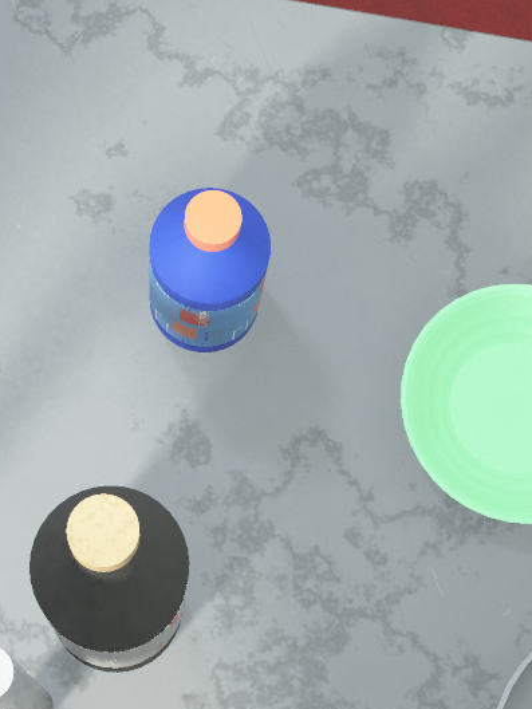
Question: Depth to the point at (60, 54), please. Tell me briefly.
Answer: Roughly 1085 mm.

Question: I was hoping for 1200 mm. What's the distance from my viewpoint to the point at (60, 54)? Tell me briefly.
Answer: I'd say 1085 mm.

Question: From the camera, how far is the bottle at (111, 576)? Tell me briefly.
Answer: Estimated at 746 mm.

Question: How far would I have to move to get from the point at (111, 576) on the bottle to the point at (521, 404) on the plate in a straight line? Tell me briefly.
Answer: roughly 377 mm

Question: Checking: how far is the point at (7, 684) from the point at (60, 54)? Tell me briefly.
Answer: Close to 501 mm.

